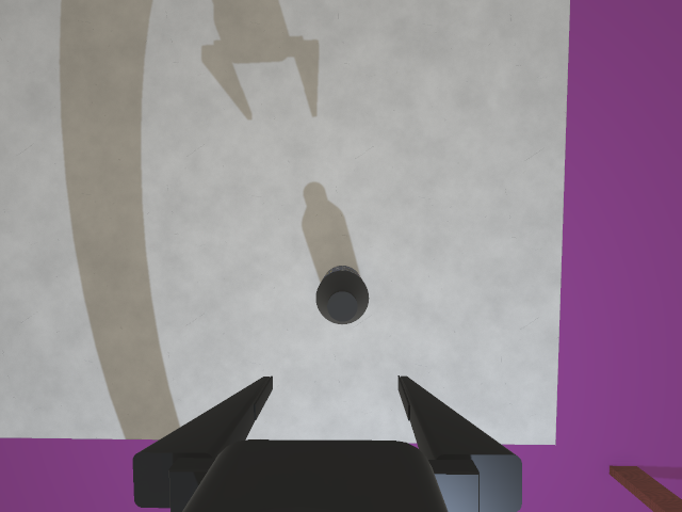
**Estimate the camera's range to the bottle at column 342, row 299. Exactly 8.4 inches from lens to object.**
8.4 inches

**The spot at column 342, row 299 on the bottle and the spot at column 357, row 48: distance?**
11.1 inches

